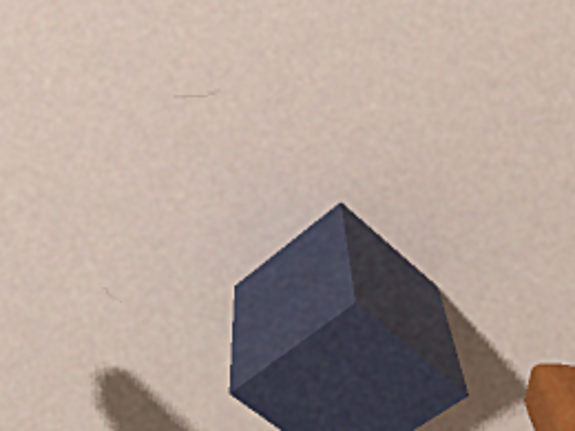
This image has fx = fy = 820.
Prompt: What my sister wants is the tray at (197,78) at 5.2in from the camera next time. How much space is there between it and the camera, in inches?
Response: 4.3

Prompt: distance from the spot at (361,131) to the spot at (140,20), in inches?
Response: 1.3

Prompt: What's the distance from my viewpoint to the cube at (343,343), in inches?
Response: 4.2

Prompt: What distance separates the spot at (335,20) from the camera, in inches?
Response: 4.1

